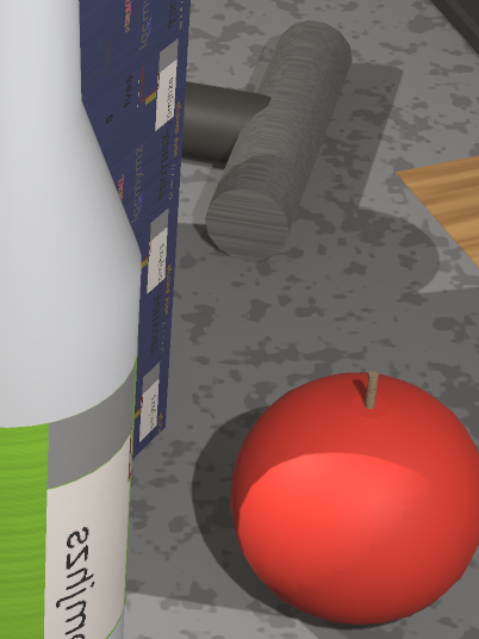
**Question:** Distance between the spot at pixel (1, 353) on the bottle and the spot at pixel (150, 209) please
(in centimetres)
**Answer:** around 14.4 cm

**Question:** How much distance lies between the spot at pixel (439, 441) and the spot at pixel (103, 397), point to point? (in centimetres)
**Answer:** around 12.1 cm

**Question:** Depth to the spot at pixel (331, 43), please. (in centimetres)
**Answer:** around 83.6 cm

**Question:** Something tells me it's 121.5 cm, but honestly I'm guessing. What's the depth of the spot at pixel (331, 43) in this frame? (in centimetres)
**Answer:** around 83.6 cm

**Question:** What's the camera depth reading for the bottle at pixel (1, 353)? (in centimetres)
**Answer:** around 50.4 cm

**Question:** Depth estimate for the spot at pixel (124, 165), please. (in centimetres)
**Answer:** around 61.8 cm

